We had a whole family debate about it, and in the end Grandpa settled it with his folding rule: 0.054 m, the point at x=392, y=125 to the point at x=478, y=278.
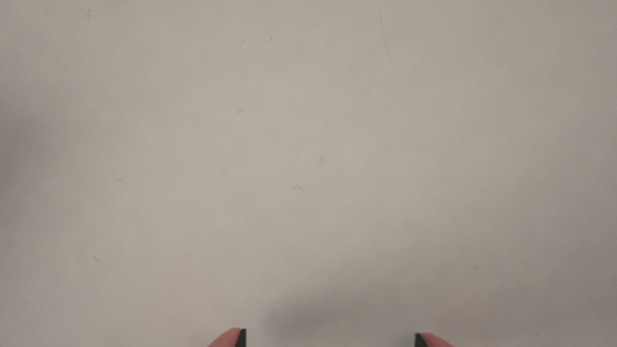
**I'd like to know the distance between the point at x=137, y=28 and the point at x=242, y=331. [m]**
Straight line: 0.095 m.

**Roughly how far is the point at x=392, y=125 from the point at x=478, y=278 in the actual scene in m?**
It's 0.054 m, as stated.

